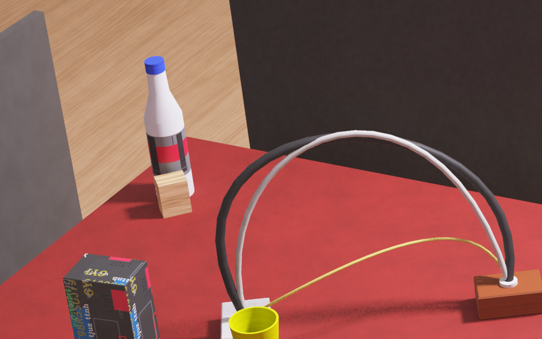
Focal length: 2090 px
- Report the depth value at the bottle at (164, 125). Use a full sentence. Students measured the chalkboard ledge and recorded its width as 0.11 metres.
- Measured from the camera, the bottle at (164, 125) is 3.2 metres away.
